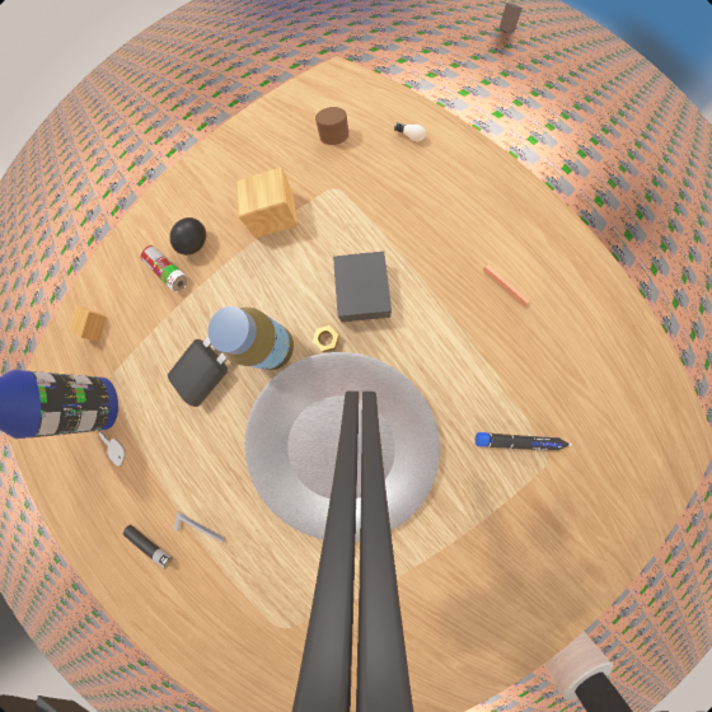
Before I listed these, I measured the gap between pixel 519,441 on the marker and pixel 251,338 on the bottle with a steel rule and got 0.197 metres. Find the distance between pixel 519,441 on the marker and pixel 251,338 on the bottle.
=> 0.197 metres
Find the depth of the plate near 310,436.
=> roughly 0.221 metres
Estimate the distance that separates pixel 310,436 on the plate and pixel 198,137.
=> roughly 1.348 metres
